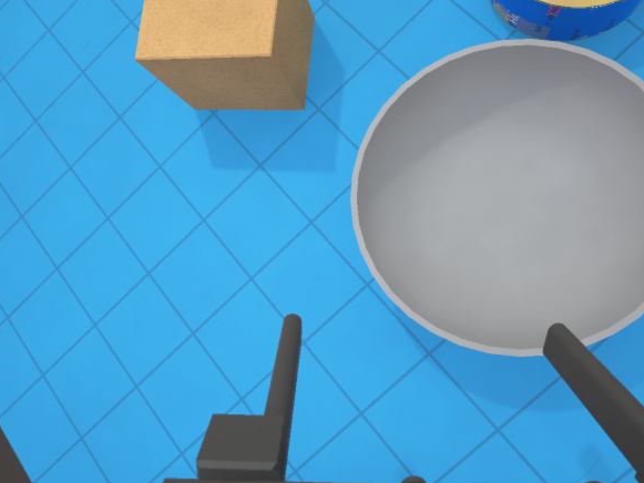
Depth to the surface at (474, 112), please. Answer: approximately 217 mm
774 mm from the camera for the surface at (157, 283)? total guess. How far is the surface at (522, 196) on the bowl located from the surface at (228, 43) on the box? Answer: approximately 166 mm
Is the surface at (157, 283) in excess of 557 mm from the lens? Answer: no
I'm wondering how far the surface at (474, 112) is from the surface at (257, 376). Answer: approximately 188 mm
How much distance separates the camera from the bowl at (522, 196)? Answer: approximately 213 mm
